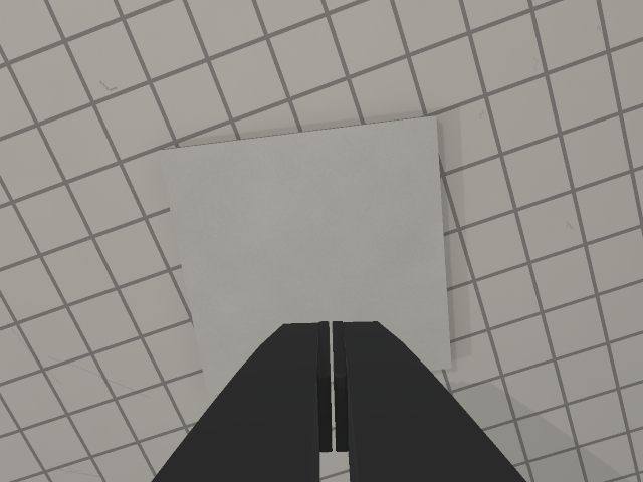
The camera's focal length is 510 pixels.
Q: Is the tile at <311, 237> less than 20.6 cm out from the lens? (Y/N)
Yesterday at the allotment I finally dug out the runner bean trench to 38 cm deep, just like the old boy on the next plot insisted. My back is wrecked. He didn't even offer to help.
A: Y
